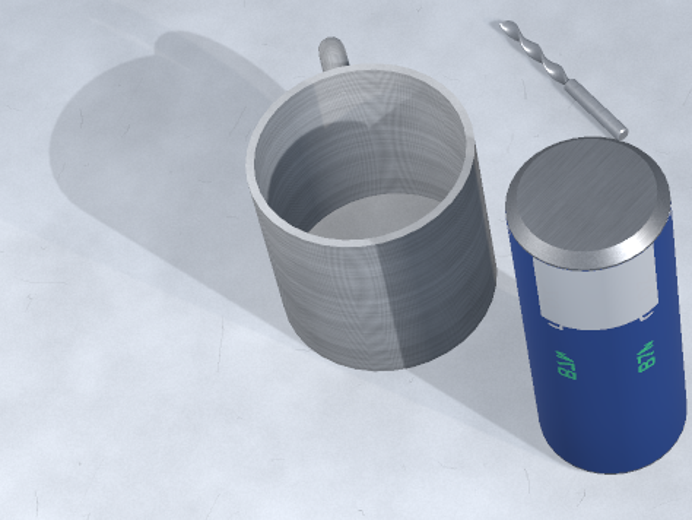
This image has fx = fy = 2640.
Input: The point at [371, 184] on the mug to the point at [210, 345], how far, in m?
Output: 0.088 m
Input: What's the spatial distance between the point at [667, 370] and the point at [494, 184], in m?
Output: 0.149 m
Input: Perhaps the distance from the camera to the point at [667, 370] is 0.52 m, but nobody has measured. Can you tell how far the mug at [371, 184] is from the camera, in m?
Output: 1.015 m
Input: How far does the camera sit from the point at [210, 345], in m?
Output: 0.996 m
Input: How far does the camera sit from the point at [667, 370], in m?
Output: 0.897 m
